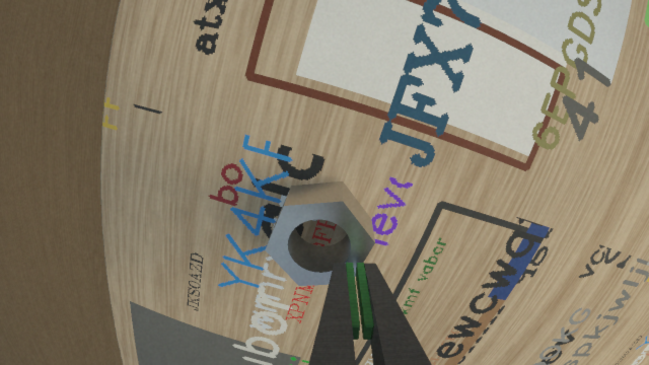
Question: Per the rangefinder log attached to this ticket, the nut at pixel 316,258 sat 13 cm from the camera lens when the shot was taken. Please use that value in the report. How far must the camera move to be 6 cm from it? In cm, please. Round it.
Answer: Going by the figure you gave, it's 7 cm.

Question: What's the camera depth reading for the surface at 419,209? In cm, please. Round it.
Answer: The depth is 13 cm.

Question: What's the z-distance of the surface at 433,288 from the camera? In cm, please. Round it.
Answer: It's 14 cm away.

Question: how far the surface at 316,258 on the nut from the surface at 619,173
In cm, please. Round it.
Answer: 15 cm

